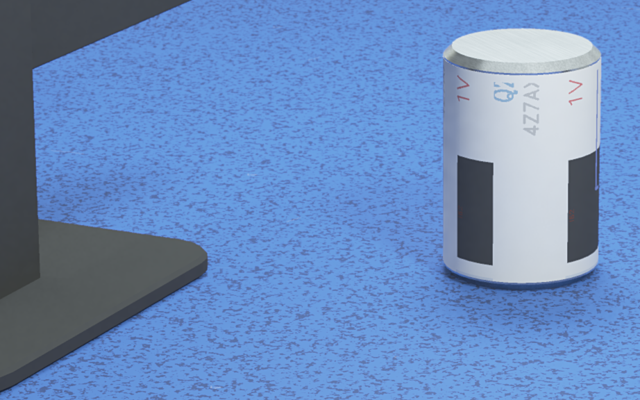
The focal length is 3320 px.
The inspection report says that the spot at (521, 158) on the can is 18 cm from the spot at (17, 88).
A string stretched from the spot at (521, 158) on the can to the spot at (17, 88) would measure 18 cm.
